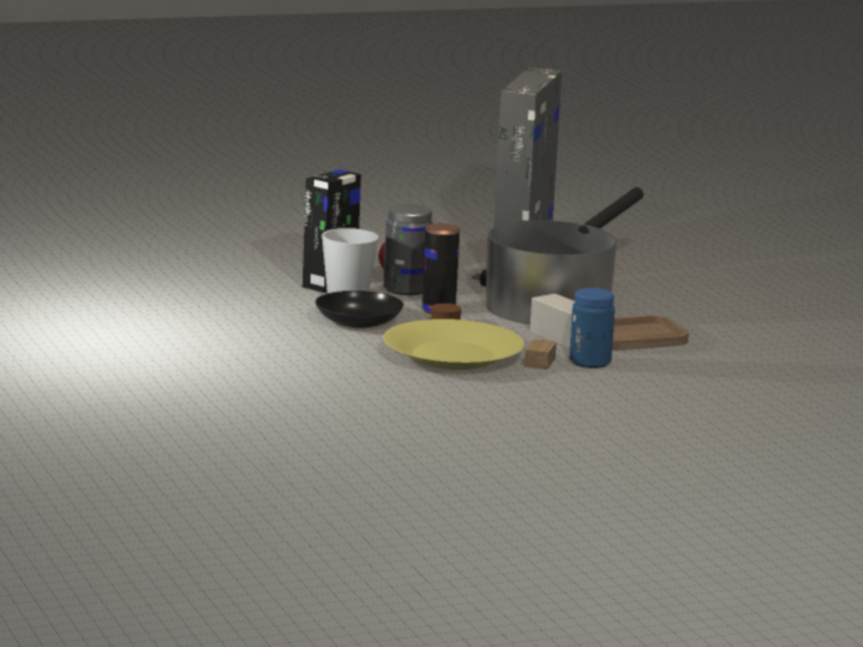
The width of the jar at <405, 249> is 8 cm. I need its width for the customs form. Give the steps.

Actual size ≈ 8.0 cm (from the question)
There's nothing to calculate: the width is 8.0 cm.
